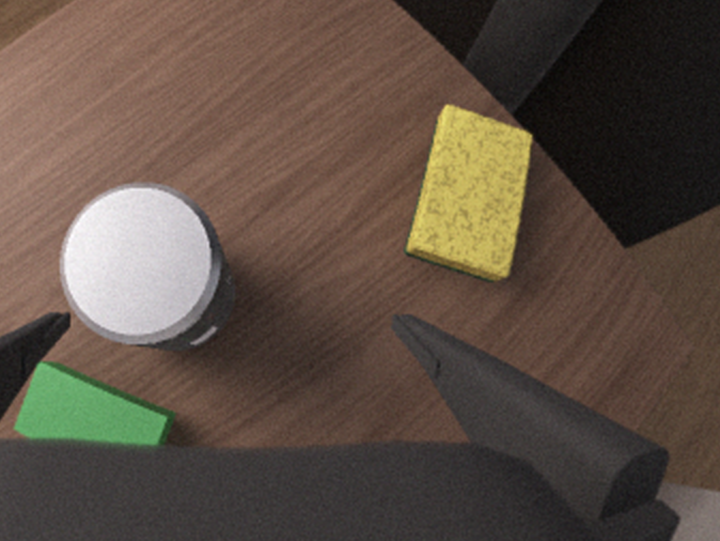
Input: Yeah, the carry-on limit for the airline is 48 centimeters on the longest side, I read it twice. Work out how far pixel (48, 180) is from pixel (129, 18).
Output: 14.4 centimeters.
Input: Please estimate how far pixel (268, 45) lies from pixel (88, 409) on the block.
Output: 27.7 centimeters.
